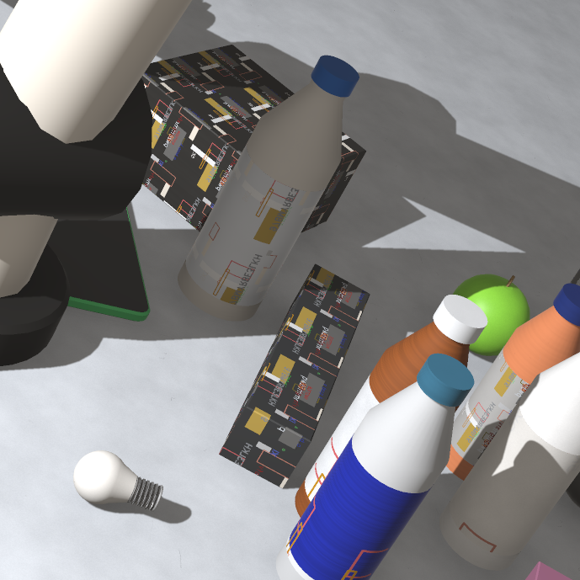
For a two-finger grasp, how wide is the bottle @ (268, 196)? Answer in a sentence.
The width across the bottle @ (268, 196) works out to 2.4 inches.
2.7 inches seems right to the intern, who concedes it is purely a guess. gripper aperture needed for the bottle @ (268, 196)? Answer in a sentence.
Width-wise, the bottle @ (268, 196) comes in at 2.4 inches.
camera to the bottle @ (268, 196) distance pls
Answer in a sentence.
The distance between the lens and the bottle @ (268, 196) is 44.7 inches.
